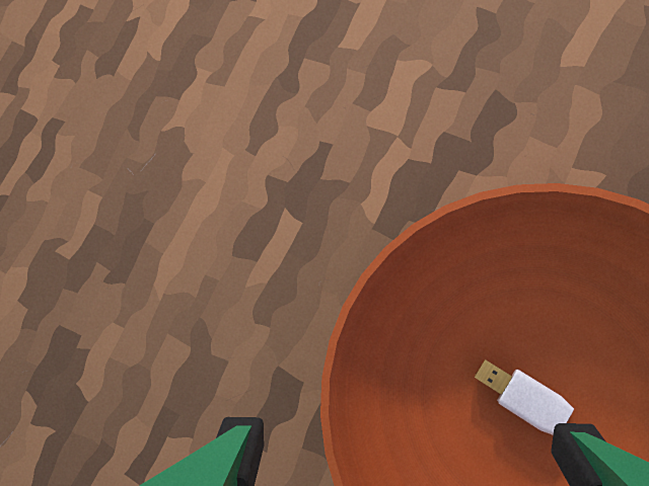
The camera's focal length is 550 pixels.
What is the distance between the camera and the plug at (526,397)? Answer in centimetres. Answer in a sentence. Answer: The camera sees the plug at (526,397) at a depth of 20.1 centimetres.
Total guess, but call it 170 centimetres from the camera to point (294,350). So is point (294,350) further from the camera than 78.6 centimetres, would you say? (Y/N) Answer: N.
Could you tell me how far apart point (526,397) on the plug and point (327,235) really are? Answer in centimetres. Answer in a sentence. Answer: The 3D distance between point (526,397) on the plug and point (327,235) comes to 10.8 centimetres.
